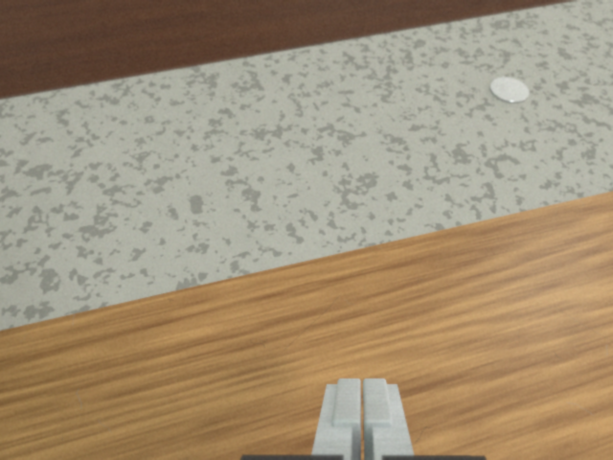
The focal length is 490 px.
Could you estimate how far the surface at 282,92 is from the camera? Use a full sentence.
The surface at 282,92 has a depth from the camera of 0.313 metres.
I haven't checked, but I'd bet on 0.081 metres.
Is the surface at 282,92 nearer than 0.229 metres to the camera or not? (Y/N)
N
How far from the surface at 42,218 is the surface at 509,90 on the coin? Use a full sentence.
The direct distance between the surface at 509,90 on the coin and the surface at 42,218 works out to 0.281 metres.
